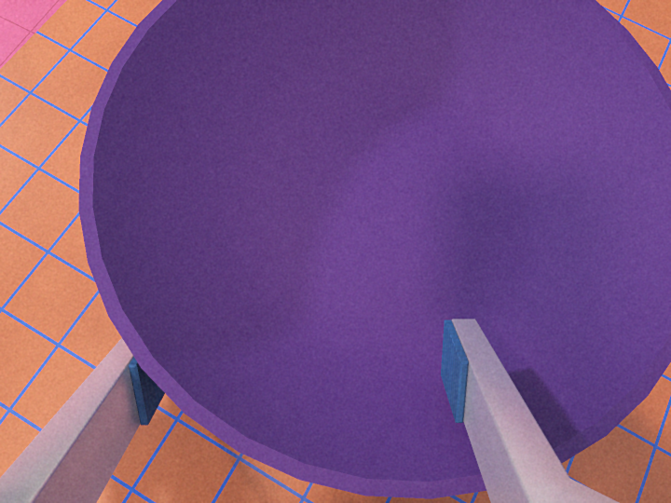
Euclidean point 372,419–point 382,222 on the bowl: 0.055 m.
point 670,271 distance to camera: 0.116 m.
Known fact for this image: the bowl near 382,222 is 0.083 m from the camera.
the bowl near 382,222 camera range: 0.083 m.
